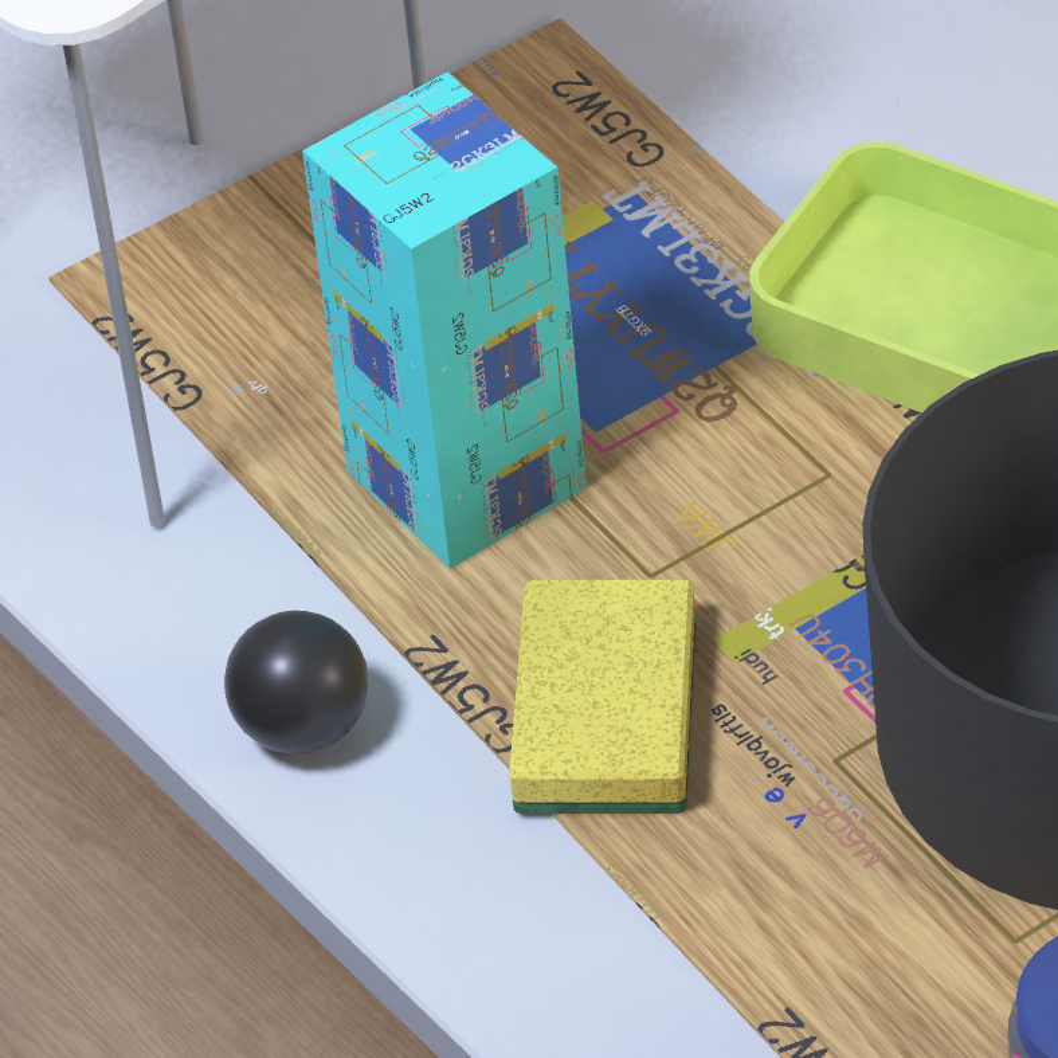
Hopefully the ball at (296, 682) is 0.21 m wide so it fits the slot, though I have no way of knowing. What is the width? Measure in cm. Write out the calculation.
Distance from the camera ≈ 201.7 cm
Edges: (224, 682), (368, 682)
Span in the image = 368 − 224 = 144 px
Focal length ≈ 5150 px
Real span = distance from the camera × span in the image / focal length = 201.7 × 144 / 5150 = 5.6 cm
